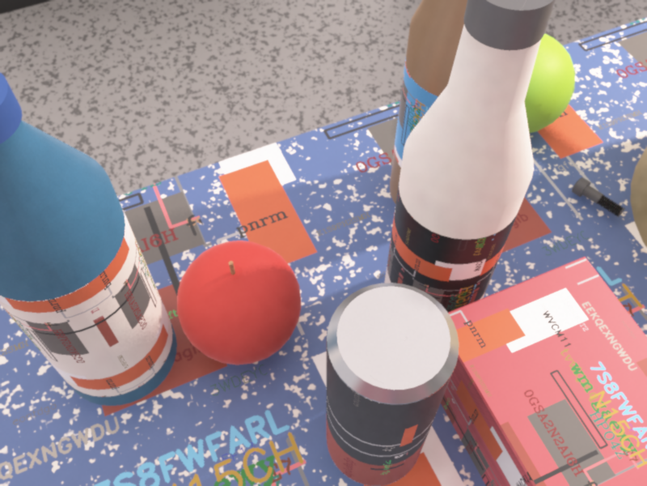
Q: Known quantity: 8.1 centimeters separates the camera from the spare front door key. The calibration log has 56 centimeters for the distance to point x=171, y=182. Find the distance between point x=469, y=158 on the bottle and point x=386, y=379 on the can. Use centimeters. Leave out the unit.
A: 11.4
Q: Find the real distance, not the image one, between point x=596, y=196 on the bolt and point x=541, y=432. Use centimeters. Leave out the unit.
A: 24.3
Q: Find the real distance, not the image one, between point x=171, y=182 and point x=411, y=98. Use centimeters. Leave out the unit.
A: 22.2
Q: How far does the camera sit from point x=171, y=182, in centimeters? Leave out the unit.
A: 56
